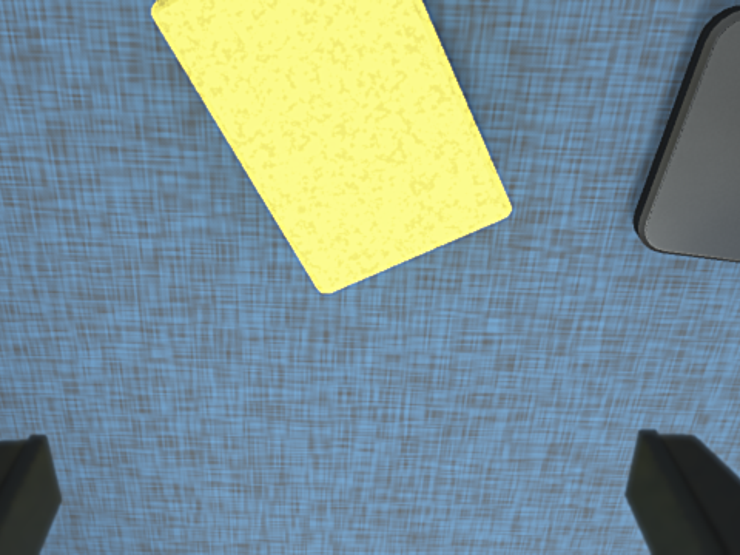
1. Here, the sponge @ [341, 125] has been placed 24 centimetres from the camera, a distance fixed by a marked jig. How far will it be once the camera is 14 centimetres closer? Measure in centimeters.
That would be 10 centimetres.
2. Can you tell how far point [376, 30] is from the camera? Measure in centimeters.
That's 22.6 centimetres.
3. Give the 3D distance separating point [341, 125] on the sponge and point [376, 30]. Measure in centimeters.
Straight line: 3 centimetres.
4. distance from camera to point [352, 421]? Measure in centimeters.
The camera is 34.9 centimetres from point [352, 421].
